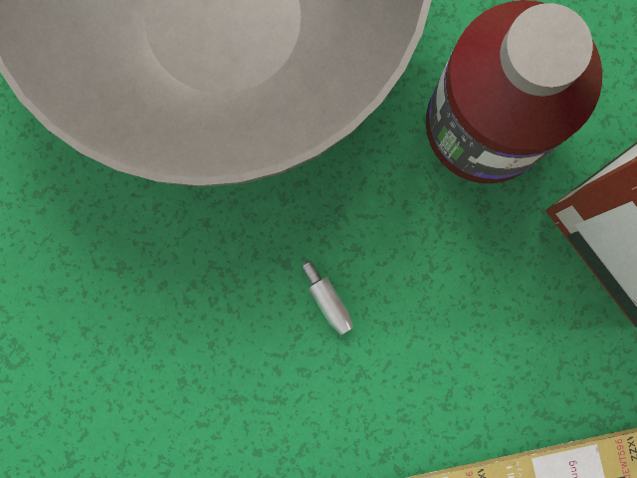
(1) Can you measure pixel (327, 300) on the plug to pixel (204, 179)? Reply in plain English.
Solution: Roughly 97 mm in a straight line.
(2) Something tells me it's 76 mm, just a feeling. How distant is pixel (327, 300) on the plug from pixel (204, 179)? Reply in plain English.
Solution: My estimate is 97 mm.
